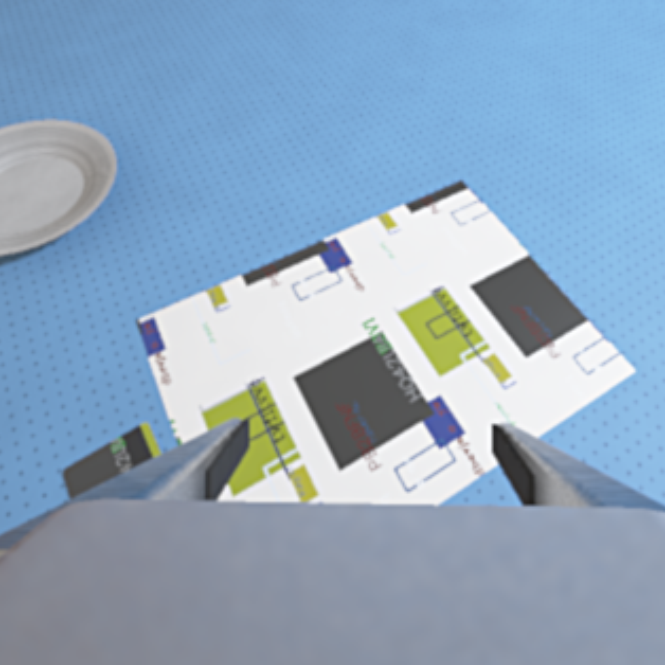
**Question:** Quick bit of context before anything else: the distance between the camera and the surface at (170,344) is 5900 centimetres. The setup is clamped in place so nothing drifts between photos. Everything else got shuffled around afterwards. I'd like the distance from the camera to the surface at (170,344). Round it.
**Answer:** Roughly 34 centimetres. The 5900 centimetres figure must have the wrong number or unit.

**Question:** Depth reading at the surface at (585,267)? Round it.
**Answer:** About 36 centimetres

